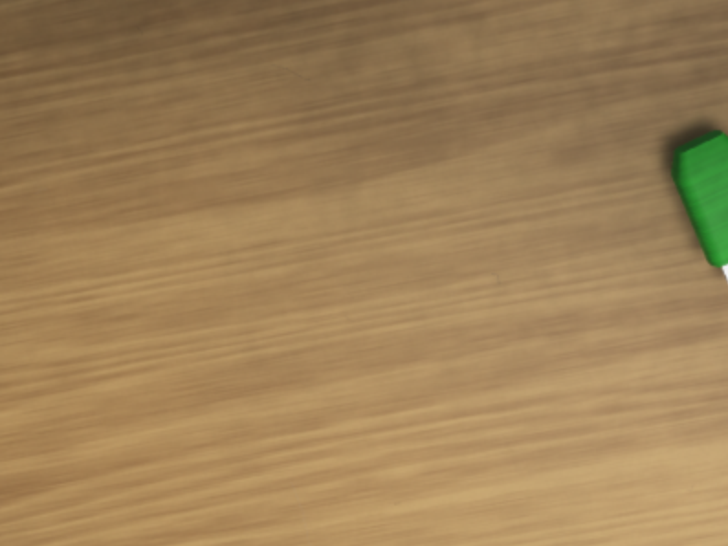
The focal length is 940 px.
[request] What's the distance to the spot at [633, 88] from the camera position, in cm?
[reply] ~24.7 centimeters
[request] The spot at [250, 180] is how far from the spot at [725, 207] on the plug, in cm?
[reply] ~12.9 centimeters
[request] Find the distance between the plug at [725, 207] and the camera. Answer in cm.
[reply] ~24.6 centimeters
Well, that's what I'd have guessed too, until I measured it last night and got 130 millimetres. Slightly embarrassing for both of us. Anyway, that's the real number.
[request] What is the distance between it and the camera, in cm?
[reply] 13 centimeters
